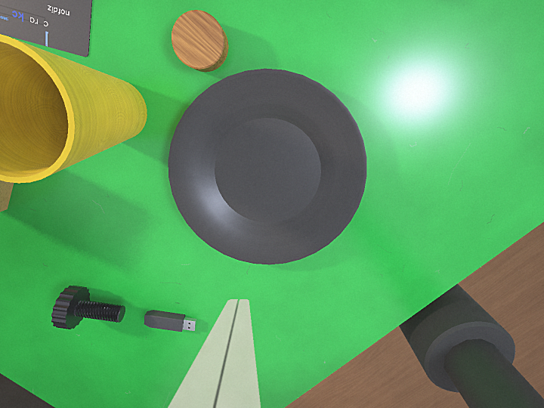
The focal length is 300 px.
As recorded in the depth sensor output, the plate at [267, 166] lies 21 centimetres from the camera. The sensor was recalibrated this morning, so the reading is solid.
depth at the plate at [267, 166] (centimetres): 21
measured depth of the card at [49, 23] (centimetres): 19
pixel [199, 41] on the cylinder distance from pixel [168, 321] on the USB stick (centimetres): 21
